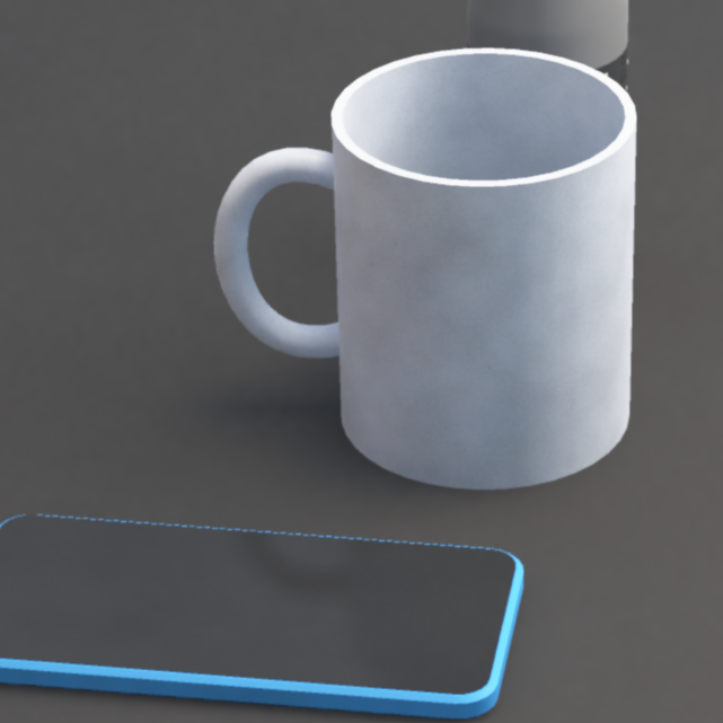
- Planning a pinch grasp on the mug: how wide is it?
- 125 mm.
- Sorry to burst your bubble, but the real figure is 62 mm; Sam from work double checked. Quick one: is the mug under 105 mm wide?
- Yep.
